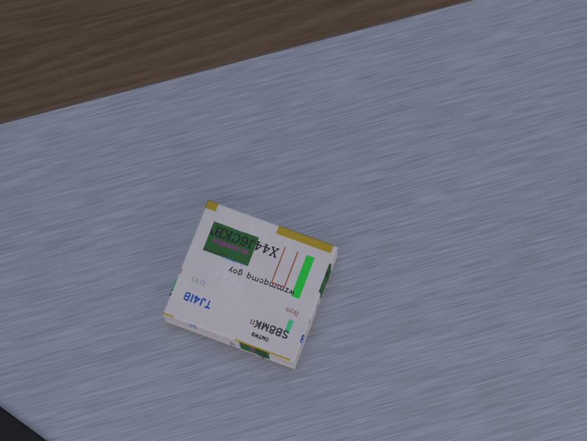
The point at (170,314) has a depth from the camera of 98.9 cm.
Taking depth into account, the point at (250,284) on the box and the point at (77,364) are 11.9 cm apart.
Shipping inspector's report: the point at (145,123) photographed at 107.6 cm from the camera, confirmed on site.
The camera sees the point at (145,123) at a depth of 107.6 cm.
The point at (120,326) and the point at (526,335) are 25.6 cm apart.
